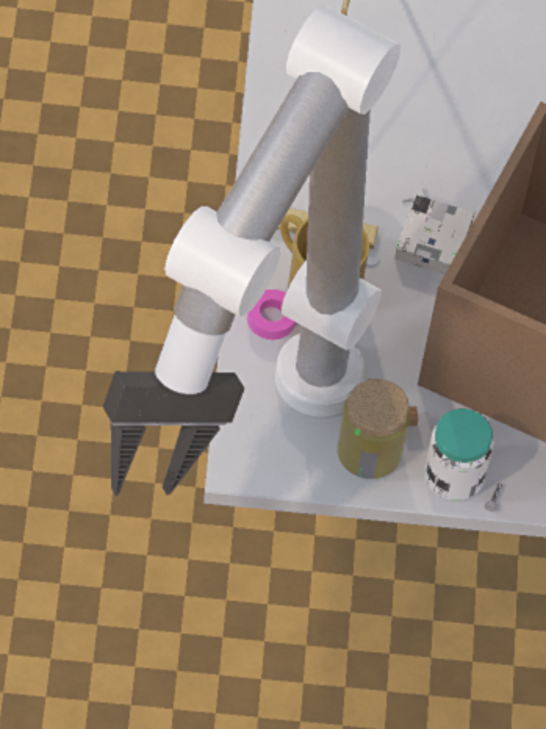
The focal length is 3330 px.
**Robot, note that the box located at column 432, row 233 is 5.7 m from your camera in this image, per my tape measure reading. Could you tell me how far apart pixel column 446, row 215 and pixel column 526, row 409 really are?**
0.42 m

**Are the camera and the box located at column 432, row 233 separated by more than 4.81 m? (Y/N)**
Y

